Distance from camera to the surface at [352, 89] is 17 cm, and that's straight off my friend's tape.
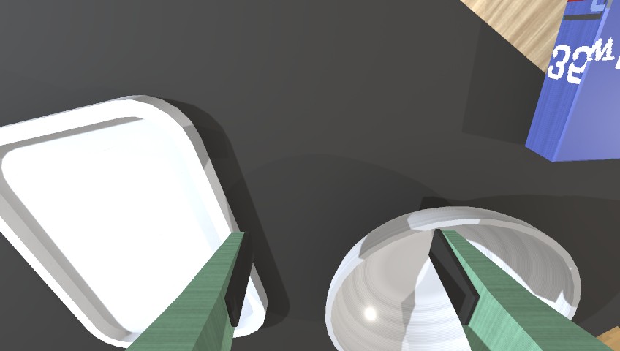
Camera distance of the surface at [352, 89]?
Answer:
17 cm.
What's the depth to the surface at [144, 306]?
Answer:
About 26 cm.
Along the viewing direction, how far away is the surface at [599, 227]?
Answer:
About 21 cm.
